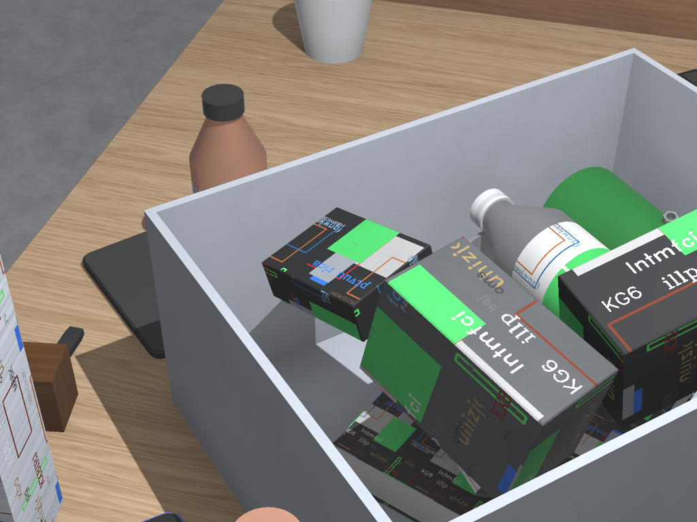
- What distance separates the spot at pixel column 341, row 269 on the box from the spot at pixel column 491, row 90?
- I get 509 mm.
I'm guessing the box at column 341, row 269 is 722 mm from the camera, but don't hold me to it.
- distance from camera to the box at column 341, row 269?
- 690 mm from the camera.
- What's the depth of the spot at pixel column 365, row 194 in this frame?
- Close to 797 mm.
